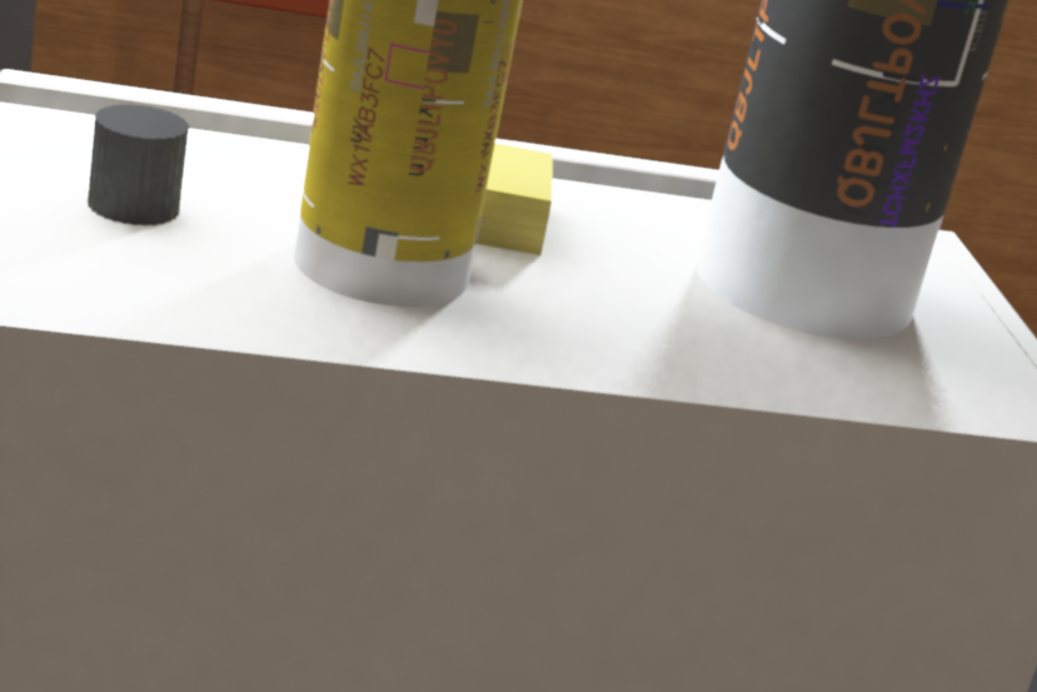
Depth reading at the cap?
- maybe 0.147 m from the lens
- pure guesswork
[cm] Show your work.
Real size ≈ 2.8 cm
Endpoints: (91, 160), (183, 170)
Size in pixels = √((183 - 91)² + (170 - 160)²) = 93 px
Focal length ≈ 1910 px
Depth = focal length × real size / size in pixels = 1910 × 2.8 / 93 = 57.5 cm
